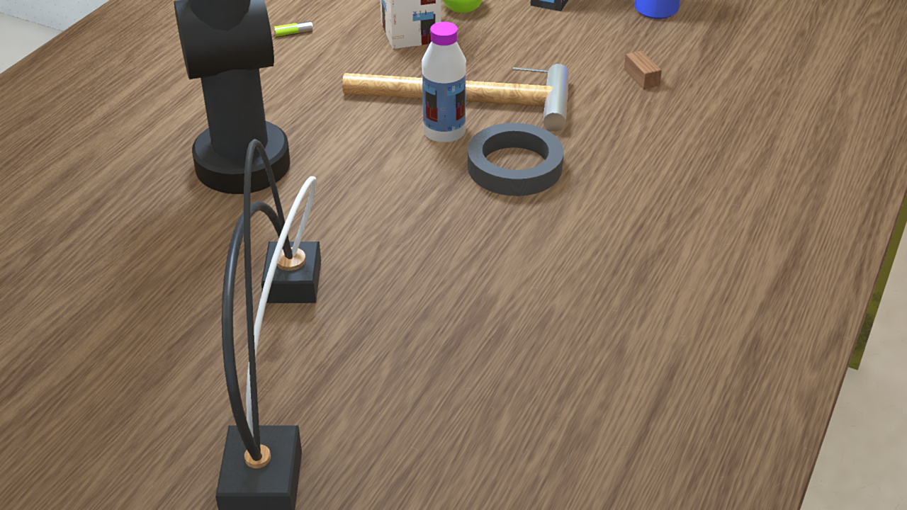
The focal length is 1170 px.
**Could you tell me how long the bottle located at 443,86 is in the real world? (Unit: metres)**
That's around 0.14 m.

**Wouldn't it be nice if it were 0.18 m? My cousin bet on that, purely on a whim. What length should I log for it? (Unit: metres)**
It's 0.14 m long.

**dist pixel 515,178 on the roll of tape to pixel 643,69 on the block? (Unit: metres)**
About 0.28 m apart.

